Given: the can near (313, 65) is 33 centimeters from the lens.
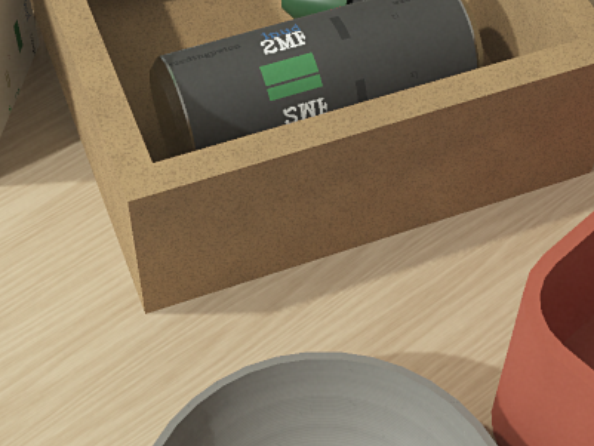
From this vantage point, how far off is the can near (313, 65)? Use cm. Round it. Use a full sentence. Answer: In camera coordinates, the can near (313, 65) has a depth of 33 centimeters.
